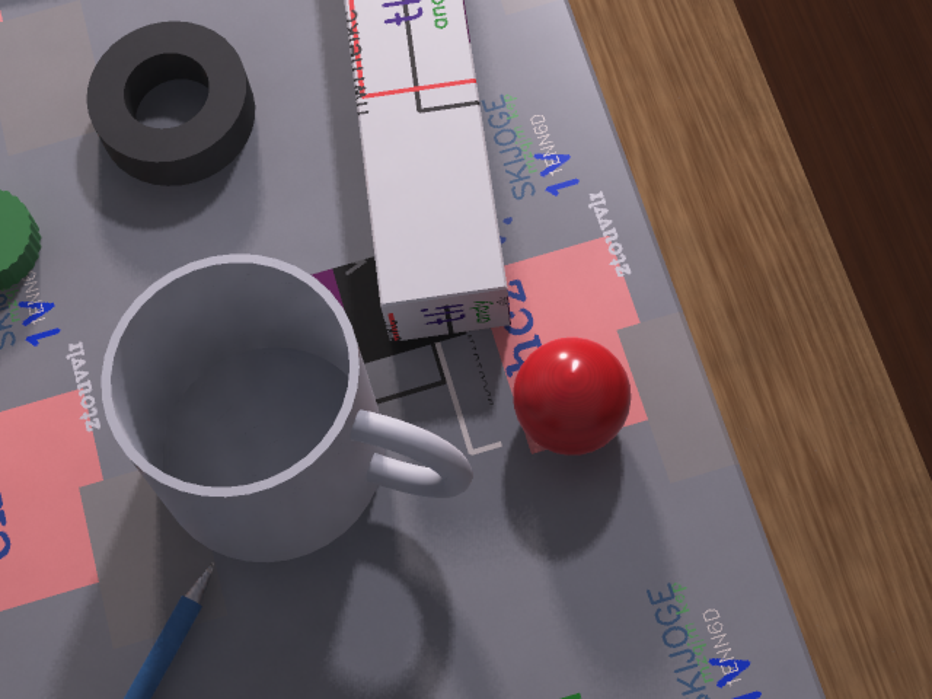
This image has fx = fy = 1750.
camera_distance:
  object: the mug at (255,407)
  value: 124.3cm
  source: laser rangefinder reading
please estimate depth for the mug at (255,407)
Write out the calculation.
Depth = 124.3 cm, as given
No estimate is needed, so the answer is 124.3 cm.
